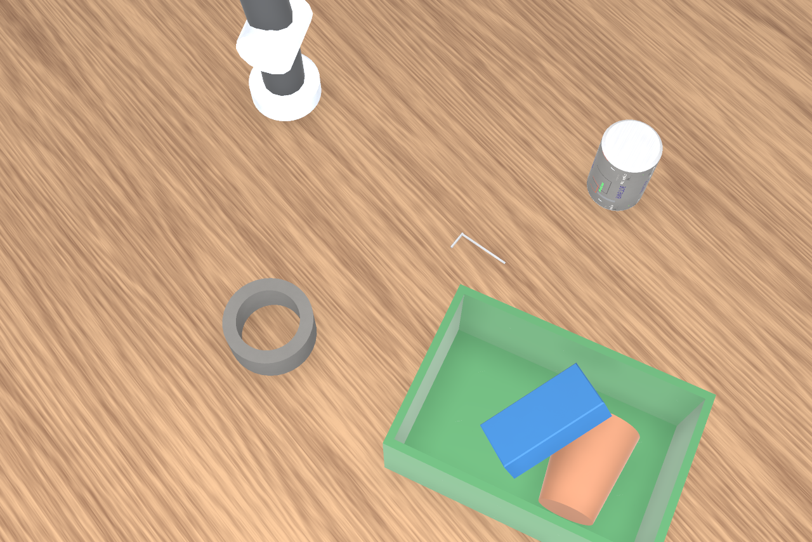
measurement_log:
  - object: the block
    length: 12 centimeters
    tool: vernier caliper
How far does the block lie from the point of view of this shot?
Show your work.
Real size ≈ 12.0 cm (from the question)
Edge pixels: (496, 452), (594, 389)
Apparent size = √((594 - 496)² + (452 - 389)²) = 117 px
Focal length ≈ 960 px
Distance from the camera = focal length · real size / apparent size = 960 · 12.0 / 117 = 98.5 cm
